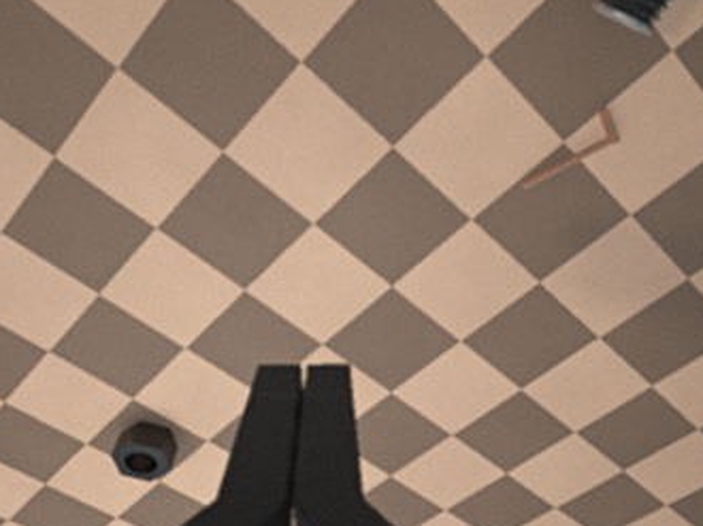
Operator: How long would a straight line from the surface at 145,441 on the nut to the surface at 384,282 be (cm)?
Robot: Roughly 14.1 cm.
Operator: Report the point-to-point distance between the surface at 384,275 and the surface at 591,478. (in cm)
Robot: Roughly 17.5 cm.
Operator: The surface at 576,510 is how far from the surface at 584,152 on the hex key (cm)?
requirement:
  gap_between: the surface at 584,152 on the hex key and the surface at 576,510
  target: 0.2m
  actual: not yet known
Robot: Roughly 21.9 cm.
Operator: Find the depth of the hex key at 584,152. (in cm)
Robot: Roughly 19.1 cm.
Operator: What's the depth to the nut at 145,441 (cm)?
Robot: Roughly 26.3 cm.
